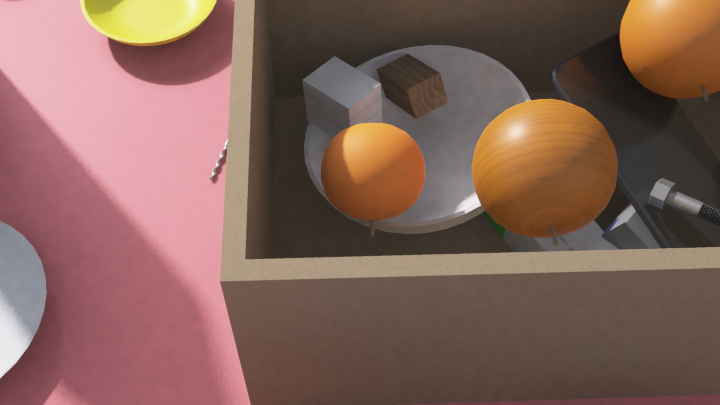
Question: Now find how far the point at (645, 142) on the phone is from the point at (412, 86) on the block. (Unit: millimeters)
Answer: 154 mm

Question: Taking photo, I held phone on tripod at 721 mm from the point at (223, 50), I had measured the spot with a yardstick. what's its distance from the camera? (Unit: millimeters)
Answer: 721 mm

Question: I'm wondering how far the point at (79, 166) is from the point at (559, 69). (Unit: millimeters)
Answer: 348 mm

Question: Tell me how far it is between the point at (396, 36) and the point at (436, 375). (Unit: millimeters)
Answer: 250 mm

